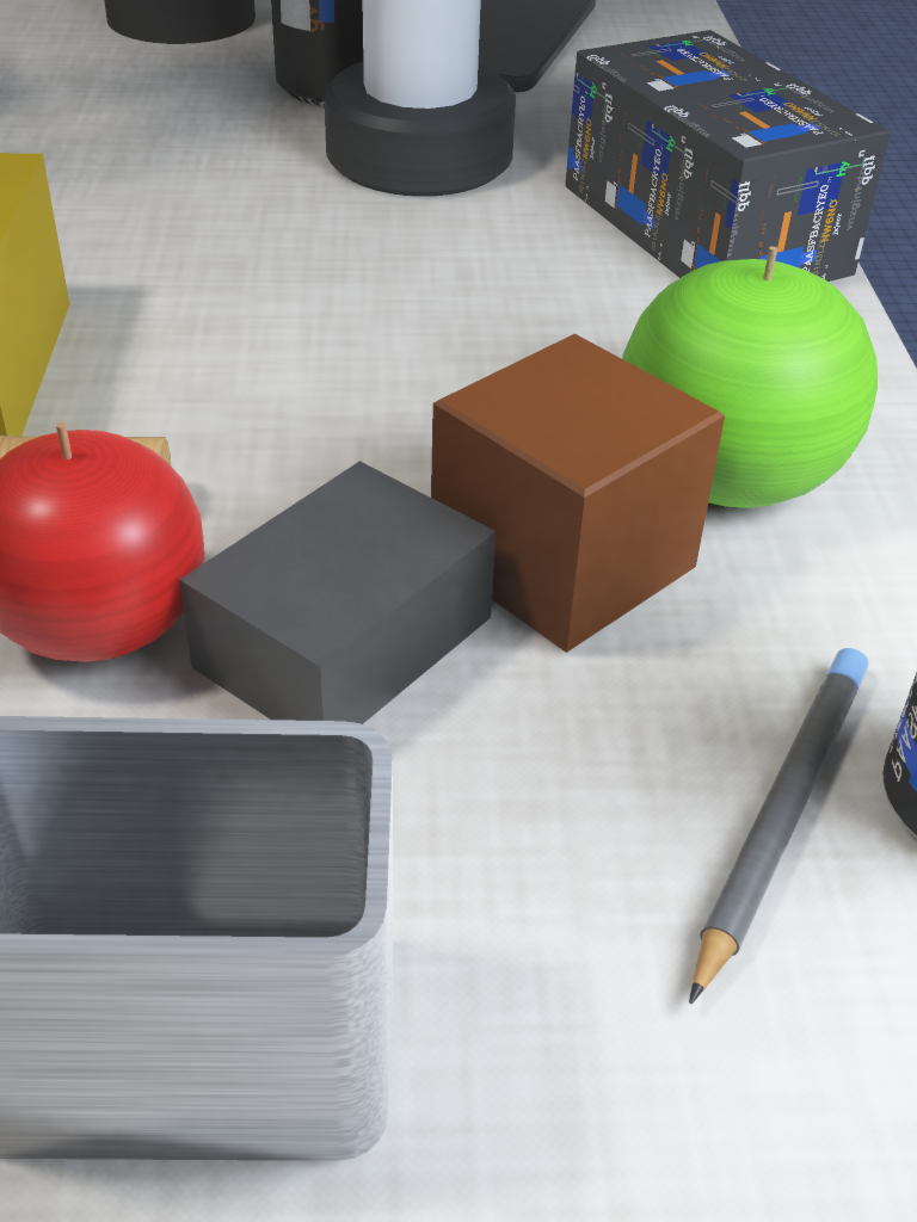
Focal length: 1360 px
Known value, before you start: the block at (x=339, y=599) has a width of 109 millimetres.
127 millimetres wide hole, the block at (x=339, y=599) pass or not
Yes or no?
Yes.
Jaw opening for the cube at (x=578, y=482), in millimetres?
Approx. 90 millimetres.
